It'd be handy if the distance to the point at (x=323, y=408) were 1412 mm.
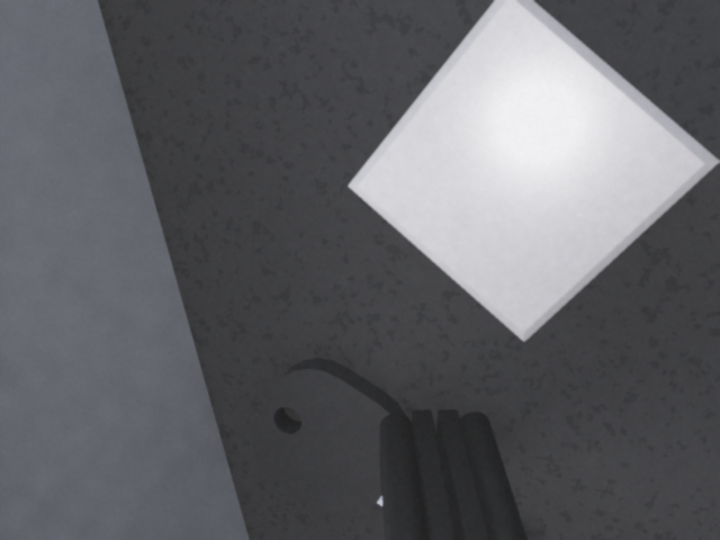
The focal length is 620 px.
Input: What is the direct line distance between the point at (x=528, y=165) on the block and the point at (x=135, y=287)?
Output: 51 mm
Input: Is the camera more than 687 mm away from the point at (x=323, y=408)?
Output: Nope
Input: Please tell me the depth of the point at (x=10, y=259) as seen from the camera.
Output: 61 mm
